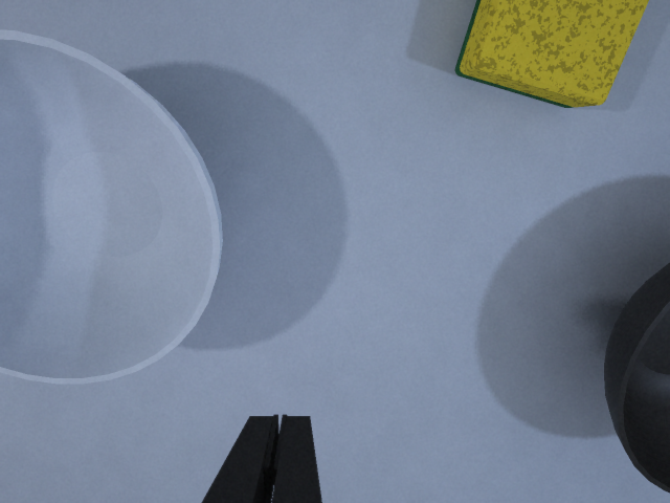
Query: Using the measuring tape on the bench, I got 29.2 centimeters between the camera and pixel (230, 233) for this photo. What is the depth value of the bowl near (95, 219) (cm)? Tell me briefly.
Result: The distance from the camera to the bowl near (95, 219) is 27.9 centimeters.
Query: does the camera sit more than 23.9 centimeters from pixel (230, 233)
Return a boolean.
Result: true
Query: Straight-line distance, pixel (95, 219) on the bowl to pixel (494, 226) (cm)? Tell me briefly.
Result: As the crow flies, pixel (95, 219) on the bowl to pixel (494, 226) is 30.2 centimeters.
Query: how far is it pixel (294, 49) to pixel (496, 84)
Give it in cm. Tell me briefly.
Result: The direct distance between pixel (294, 49) and pixel (496, 84) works out to 14 centimeters.
